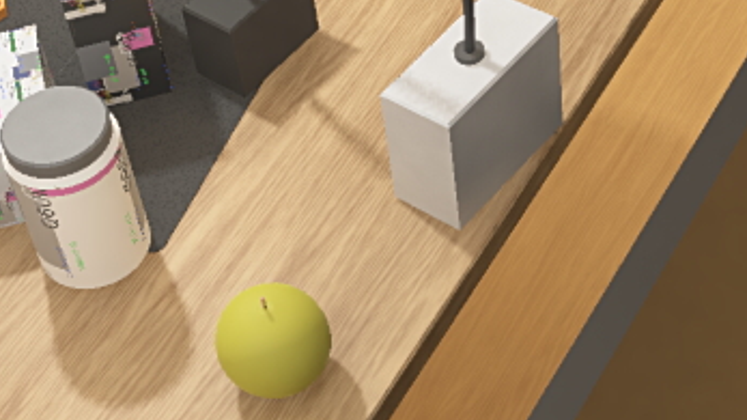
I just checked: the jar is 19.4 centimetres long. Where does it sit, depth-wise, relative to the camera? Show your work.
Physical size = 19.4 cm (your figure)
Edge pixels: (43, 91), (107, 284)
Apparent size = √((107 - 43)² + (284 - 91)²) = 203 px
Focal length ≈ 1780 px
Depth = focal length × physical size / apparent size = 1780 × 19.4 / 203 = 170.1 cm
